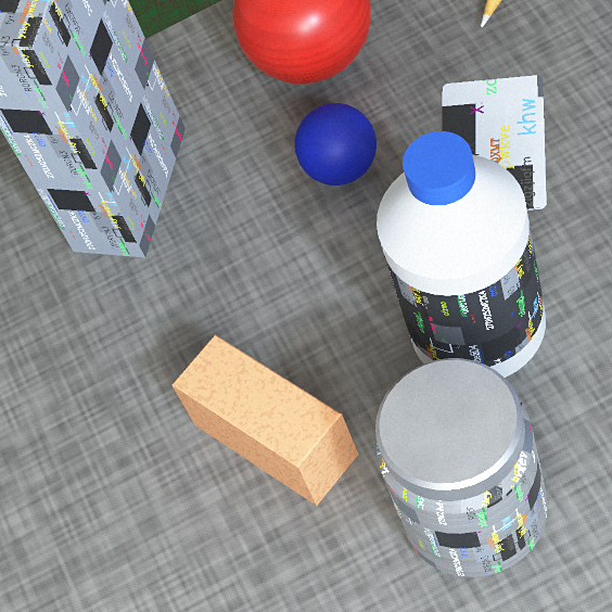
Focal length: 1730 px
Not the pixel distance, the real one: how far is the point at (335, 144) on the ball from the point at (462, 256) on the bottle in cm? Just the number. 15.3
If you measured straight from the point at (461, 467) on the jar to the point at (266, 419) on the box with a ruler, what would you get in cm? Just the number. 12.4
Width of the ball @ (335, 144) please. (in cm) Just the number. 4.1
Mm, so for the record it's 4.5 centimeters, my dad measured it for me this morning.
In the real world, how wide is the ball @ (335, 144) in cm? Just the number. 4.5
